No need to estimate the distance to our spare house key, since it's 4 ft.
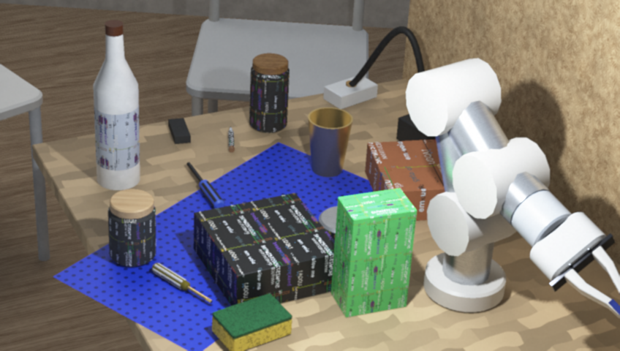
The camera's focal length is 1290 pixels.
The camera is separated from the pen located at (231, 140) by 8 ft.
